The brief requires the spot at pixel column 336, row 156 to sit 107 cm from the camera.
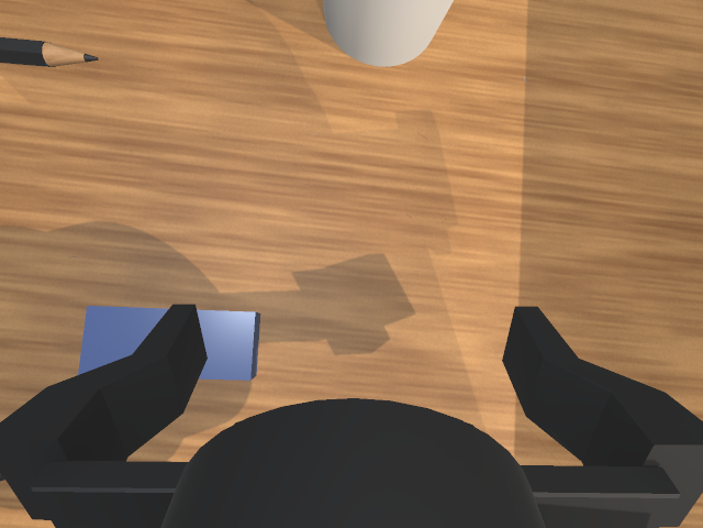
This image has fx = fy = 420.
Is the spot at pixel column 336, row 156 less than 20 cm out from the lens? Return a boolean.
true
